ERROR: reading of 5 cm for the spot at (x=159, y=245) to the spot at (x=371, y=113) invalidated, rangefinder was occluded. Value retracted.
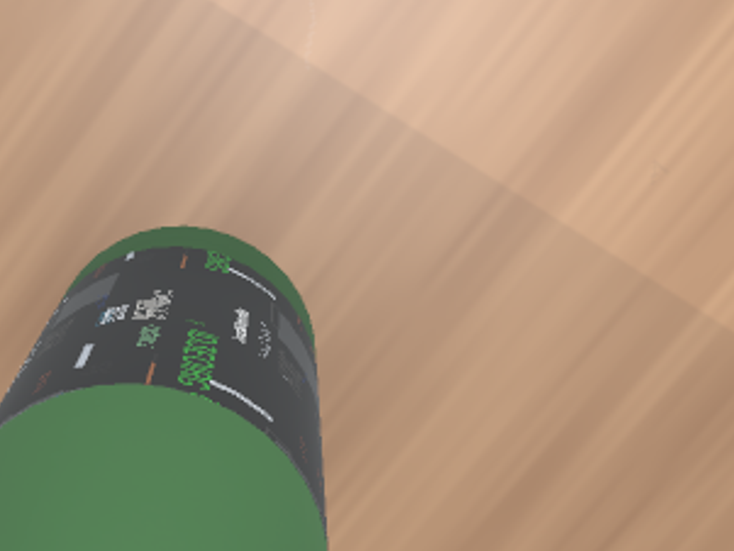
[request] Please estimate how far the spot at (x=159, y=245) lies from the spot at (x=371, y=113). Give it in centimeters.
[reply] 4
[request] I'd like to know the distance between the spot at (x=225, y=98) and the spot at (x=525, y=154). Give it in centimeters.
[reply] 5
